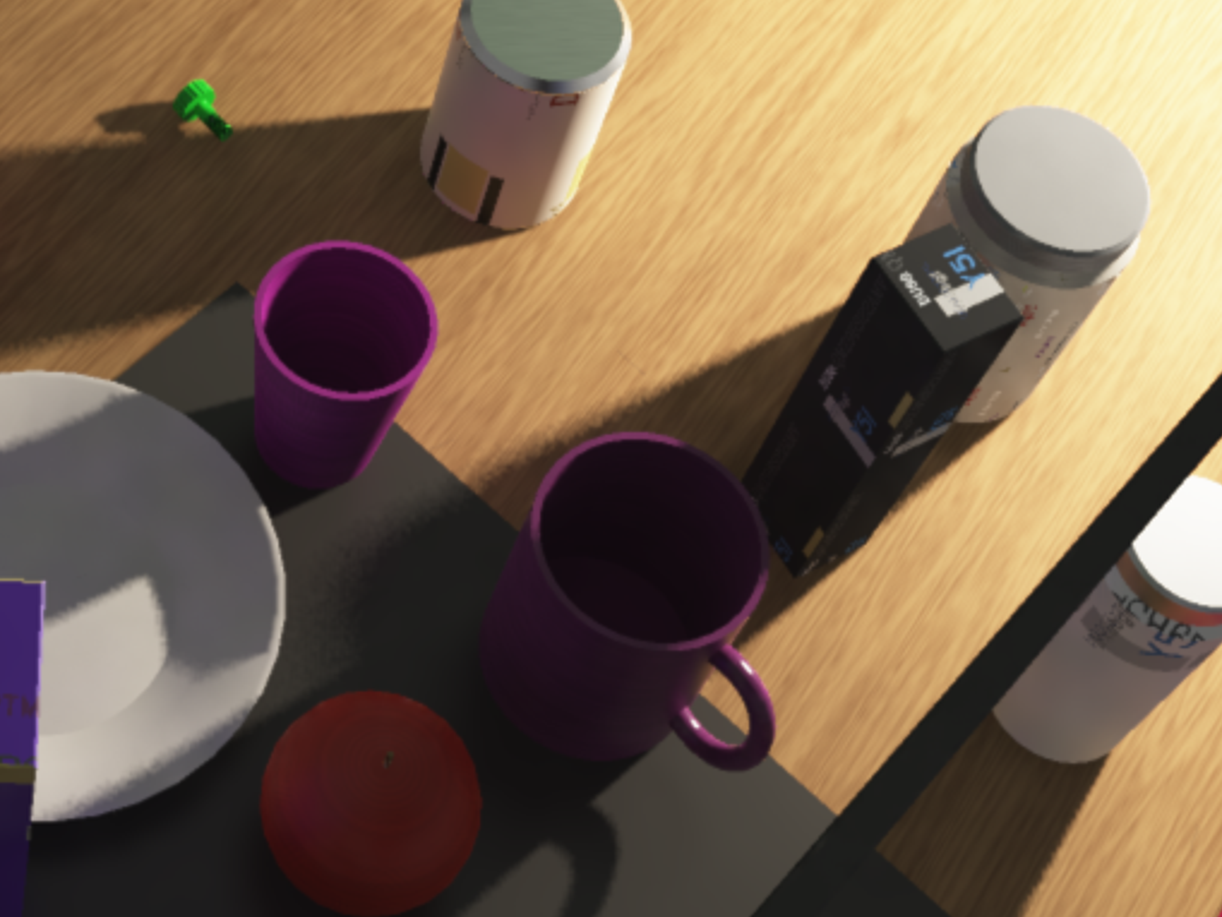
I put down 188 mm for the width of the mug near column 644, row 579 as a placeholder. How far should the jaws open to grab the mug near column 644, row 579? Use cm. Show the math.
Depth ≈ 95.6 cm
Endpoints: (488, 602), (755, 602)
Size in pixels = 755 − 488 = 267 px
Focal length ≈ 2500 px
True size = depth × size in pixels / focal length = 95.6 × 267 / 2500 = 10.2 cm
